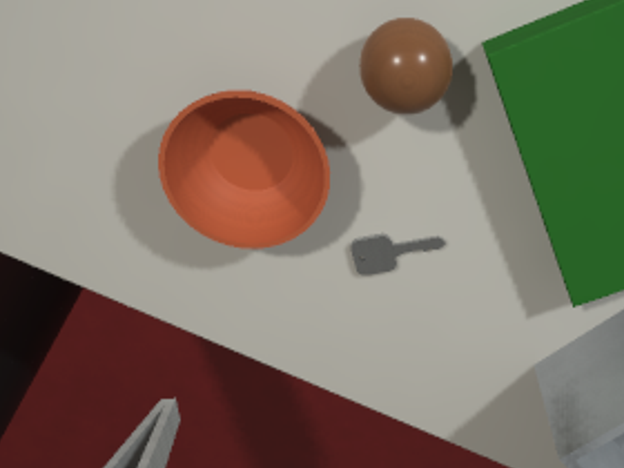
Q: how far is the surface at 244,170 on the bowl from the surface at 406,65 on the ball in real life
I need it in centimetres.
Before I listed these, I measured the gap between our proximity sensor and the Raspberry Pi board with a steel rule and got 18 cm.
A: 11.8 cm
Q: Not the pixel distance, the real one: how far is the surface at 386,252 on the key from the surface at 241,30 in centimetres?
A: 14.4 cm
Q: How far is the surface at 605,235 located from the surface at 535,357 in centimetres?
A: 10.8 cm
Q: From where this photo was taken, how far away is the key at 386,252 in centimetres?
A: 47.7 cm
